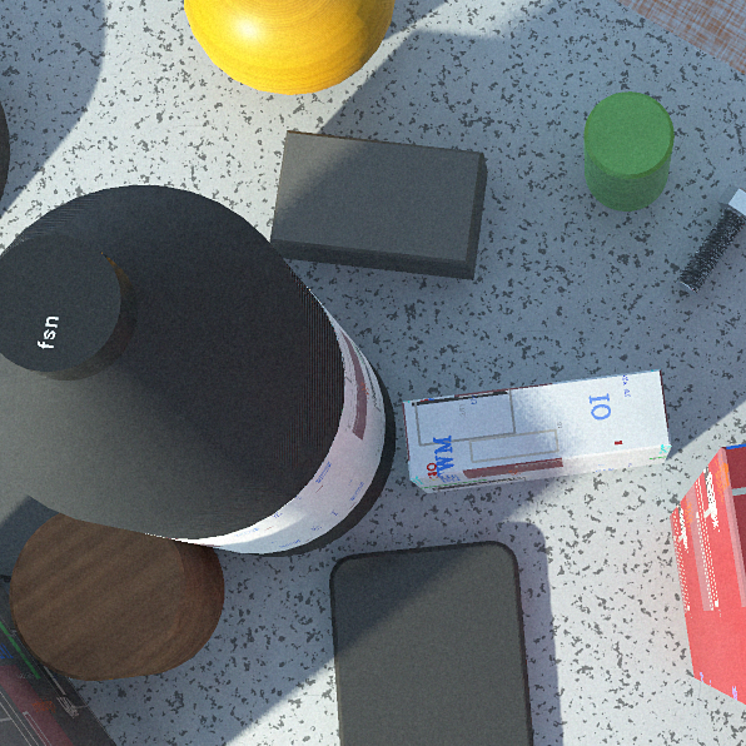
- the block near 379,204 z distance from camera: 0.71 metres.
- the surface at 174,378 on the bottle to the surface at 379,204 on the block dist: 0.26 metres.
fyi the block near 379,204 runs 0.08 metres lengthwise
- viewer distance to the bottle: 0.48 metres.
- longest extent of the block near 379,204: 0.08 metres.
